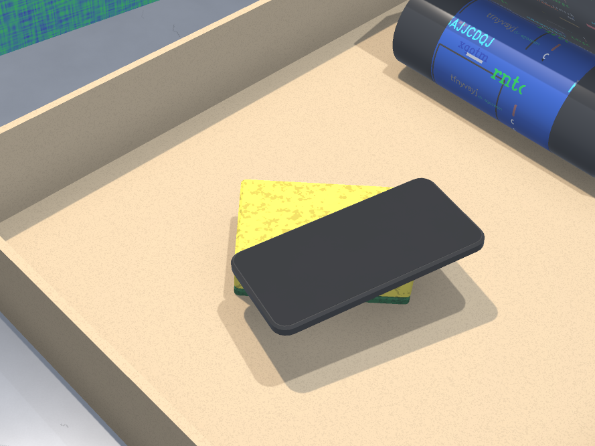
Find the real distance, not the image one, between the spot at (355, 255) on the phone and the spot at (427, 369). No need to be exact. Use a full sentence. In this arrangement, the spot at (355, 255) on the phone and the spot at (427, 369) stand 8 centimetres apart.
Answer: Measured in 3D, the distance from the spot at (355, 255) on the phone to the spot at (427, 369) is 8 centimetres.
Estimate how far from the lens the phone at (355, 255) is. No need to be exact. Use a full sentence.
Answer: Along the camera's viewing axis, the phone at (355, 255) is 57 centimetres out.
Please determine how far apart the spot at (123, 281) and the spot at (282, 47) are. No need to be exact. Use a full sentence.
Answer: A straight line from the spot at (123, 281) to the spot at (282, 47) would be 25 centimetres long.
